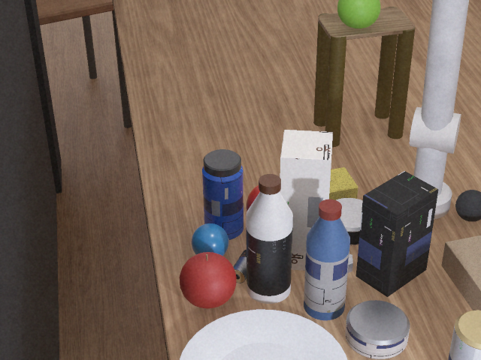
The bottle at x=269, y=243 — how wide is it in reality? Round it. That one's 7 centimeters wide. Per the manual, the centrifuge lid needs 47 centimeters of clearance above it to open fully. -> 7 centimeters
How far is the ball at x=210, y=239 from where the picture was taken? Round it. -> 146 centimeters
